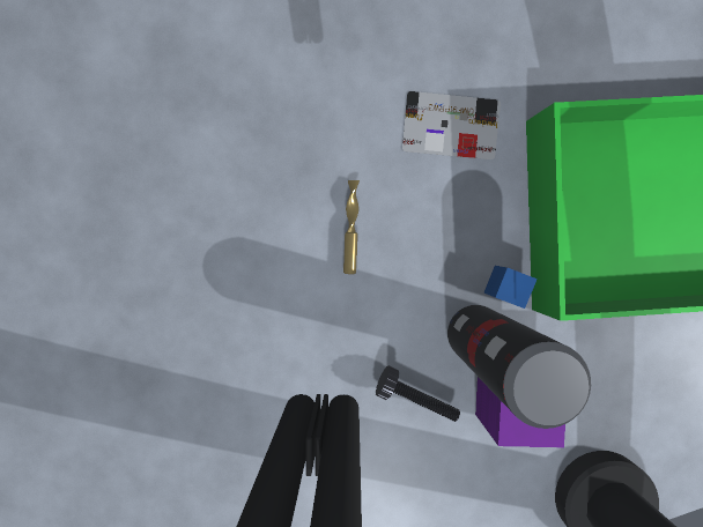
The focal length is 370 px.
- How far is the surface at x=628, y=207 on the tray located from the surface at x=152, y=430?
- about 19.4 in
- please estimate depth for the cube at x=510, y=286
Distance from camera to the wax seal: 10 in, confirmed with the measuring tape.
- about 12.6 in
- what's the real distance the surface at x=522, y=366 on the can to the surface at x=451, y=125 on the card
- about 8.8 in
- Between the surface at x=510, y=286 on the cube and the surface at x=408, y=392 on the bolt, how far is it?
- about 5.1 in
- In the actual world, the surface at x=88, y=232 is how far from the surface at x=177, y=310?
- about 4.2 in
